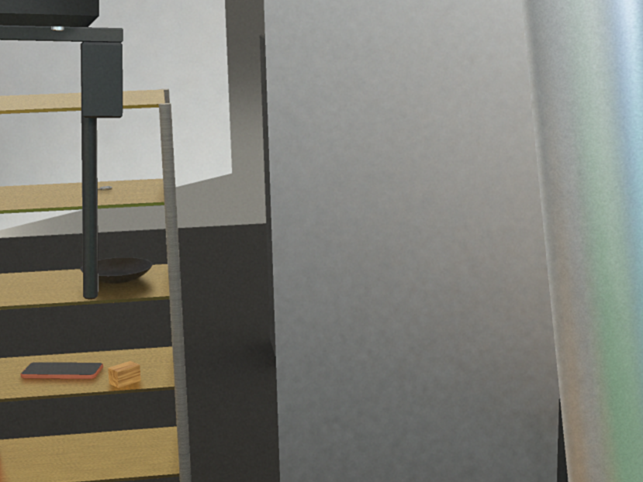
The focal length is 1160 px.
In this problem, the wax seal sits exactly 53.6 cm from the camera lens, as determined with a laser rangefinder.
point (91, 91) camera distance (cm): 47.8
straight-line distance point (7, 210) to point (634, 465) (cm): 175.1
